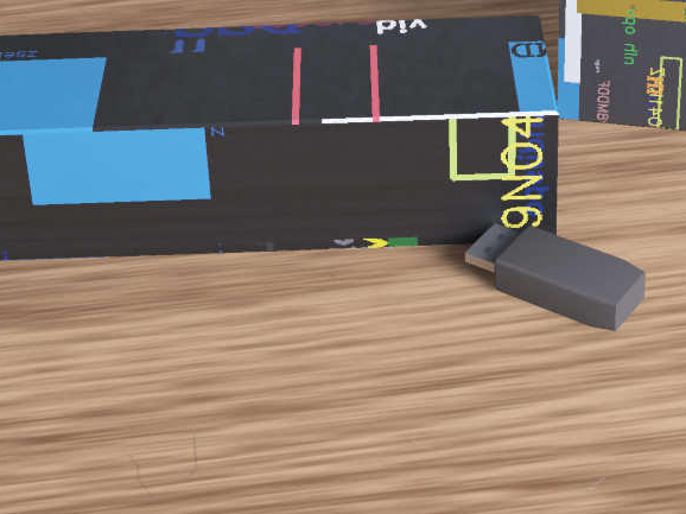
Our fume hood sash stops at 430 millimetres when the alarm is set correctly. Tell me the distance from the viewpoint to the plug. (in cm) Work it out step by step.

Actual size ~ 4.2 cm
Edges: (473, 244), (637, 304)
Size in the image = sqrt((637 - 473)**2 + (304 - 244)**2) = 175 px
Focal length ~ 1870 px
Distance from the camera = focal length * actual size / size in the image = 1870 * 4.2 / 175 = 44.9 cm
